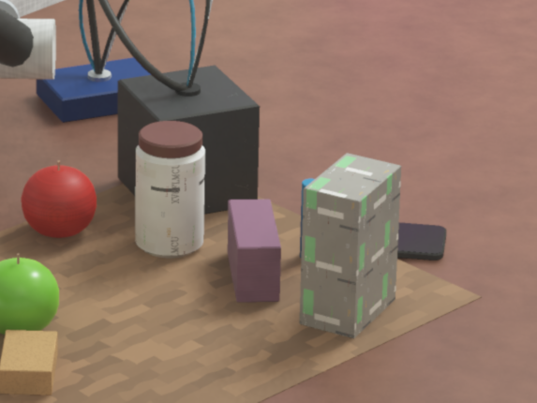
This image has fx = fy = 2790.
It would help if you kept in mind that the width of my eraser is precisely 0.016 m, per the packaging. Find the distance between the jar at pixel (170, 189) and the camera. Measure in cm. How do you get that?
Real size ≈ 6.9 cm
Edge pixels: (135, 188), (203, 189)
Size in the image = sqrt((203 - 135)^2 + (189 - 188)^2) = 68 px
Distance = focal length * real size / size in the image = 2790 * 6.9 / 68 = 283.1 cm
